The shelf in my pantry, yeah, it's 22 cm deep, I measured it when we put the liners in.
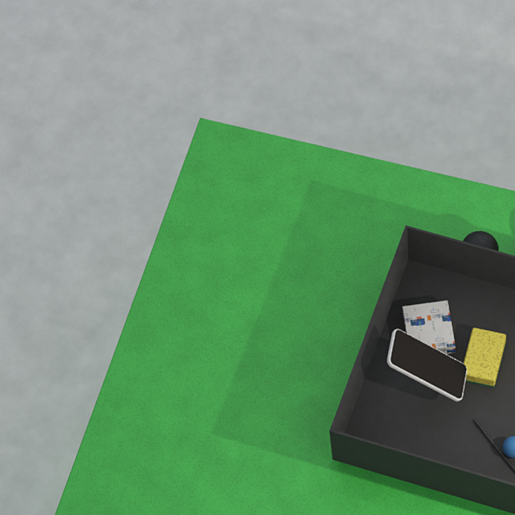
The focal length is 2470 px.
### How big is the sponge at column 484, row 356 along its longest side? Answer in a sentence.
It measures roughly 10 cm.

